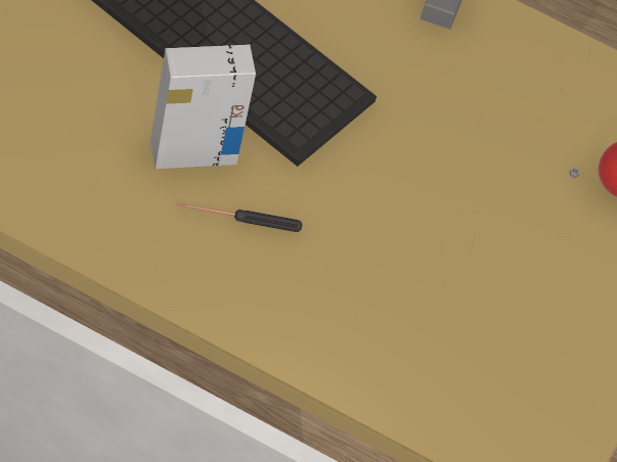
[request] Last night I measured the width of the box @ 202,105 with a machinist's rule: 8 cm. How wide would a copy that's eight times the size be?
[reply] 64 cm.
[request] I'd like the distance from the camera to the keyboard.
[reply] Around 239 cm.
